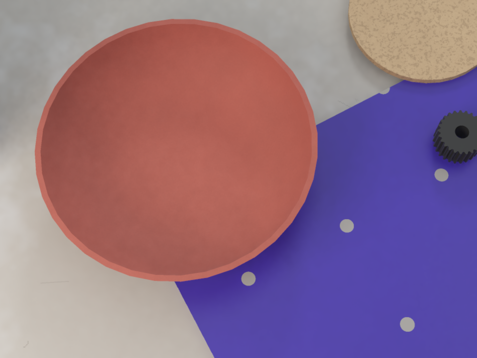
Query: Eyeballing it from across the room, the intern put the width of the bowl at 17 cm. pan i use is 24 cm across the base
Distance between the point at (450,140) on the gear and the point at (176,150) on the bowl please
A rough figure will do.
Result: 15 cm
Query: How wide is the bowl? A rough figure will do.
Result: 14 cm
